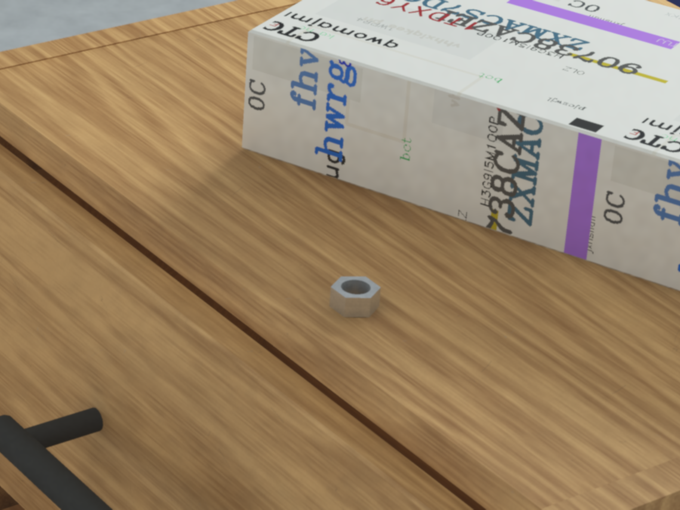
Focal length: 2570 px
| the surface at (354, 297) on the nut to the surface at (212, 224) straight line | 69 mm |
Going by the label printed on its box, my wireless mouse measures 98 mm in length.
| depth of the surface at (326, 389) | 979 mm |
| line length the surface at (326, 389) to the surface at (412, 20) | 190 mm |
